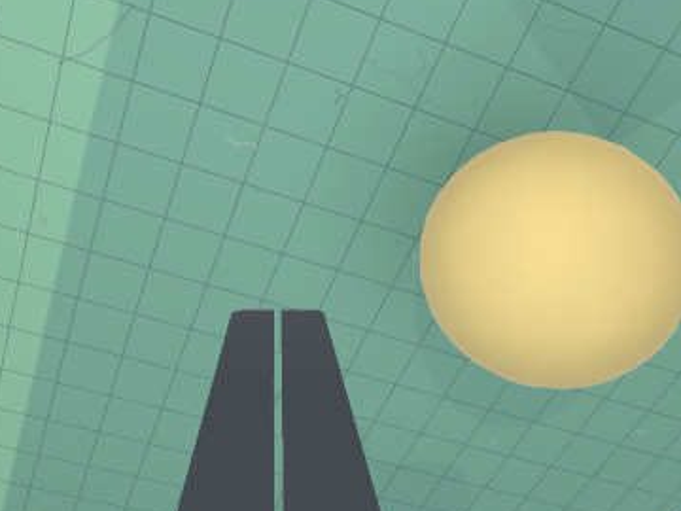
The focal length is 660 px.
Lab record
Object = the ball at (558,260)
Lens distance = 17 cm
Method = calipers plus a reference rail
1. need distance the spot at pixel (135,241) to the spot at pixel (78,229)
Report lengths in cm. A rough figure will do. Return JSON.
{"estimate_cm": 2}
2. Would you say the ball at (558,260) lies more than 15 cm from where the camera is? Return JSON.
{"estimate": true}
